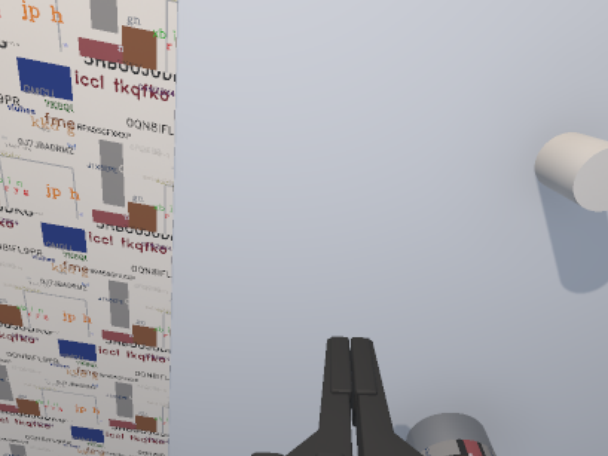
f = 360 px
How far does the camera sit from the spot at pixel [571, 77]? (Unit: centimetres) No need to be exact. approx. 12 cm
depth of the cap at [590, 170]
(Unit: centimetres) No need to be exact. approx. 11 cm
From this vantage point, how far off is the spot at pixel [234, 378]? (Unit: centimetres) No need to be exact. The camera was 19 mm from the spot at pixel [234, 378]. It looks closer to 19 cm, so I'd double-check that 19 mm.
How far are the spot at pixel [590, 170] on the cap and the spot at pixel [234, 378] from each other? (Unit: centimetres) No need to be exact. approx. 18 cm
